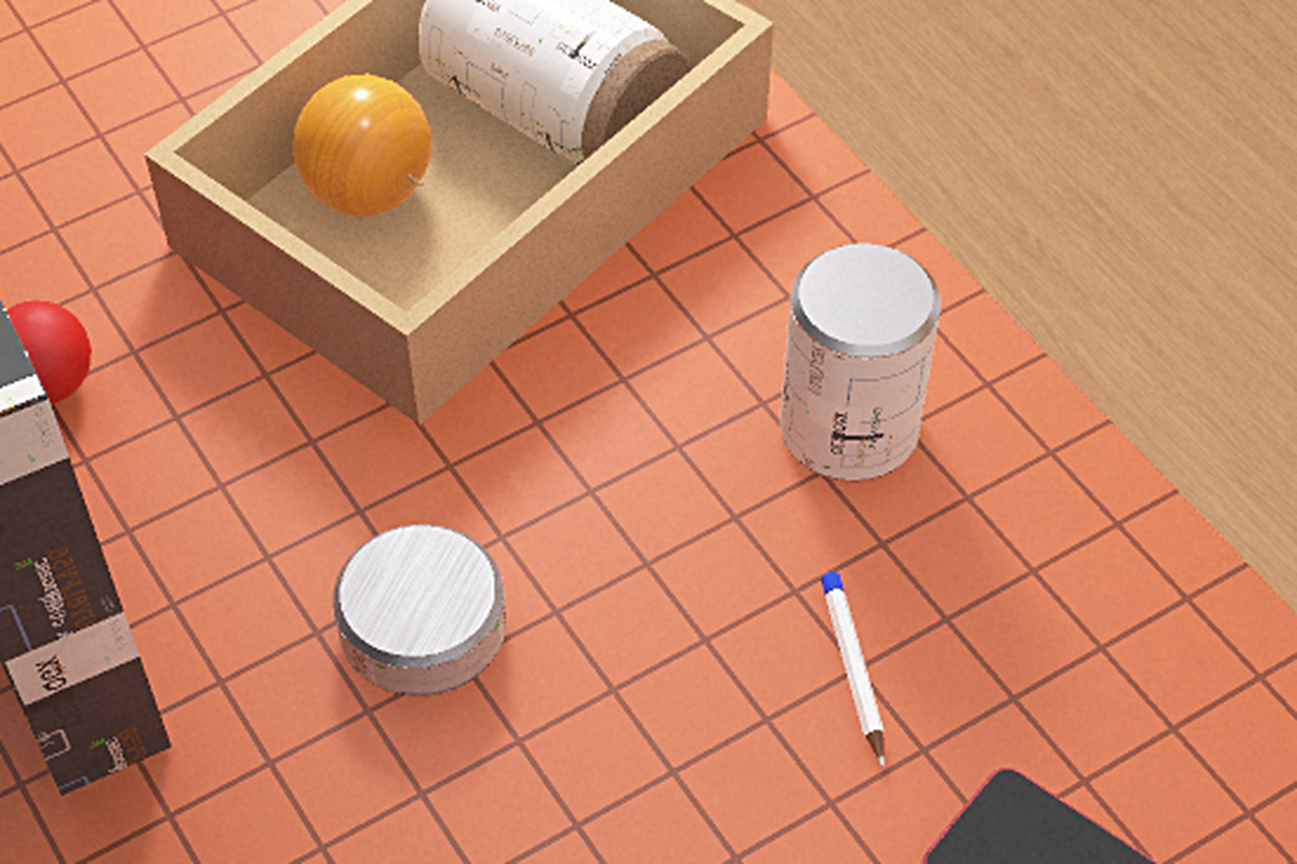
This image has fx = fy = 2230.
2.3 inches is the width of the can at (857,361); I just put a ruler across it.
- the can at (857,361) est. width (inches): 2.3
